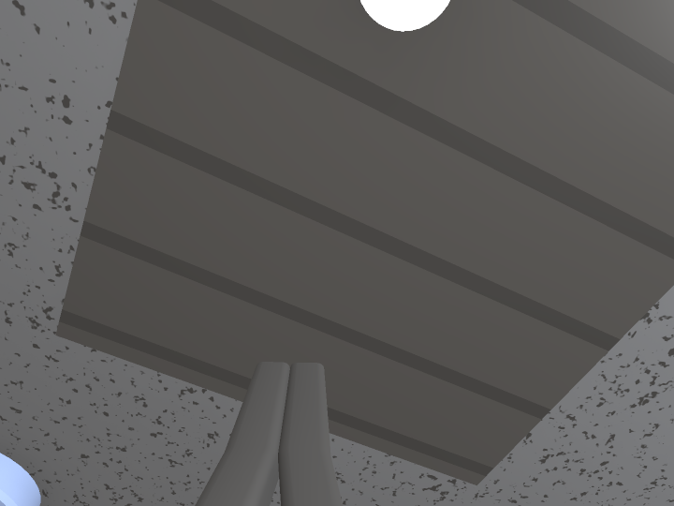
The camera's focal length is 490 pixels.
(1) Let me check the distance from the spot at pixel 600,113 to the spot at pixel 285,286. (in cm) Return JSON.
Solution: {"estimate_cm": 15.5}
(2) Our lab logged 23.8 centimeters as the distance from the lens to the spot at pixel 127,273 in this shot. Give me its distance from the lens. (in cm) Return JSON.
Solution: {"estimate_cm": 23.8}
